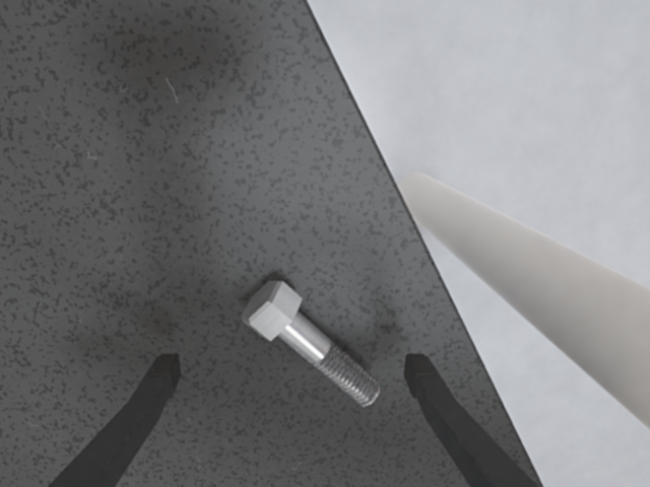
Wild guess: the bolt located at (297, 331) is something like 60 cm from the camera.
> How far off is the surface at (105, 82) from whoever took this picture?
16.4 cm
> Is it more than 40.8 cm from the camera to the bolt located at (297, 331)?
nope
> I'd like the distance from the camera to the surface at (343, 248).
20.1 cm
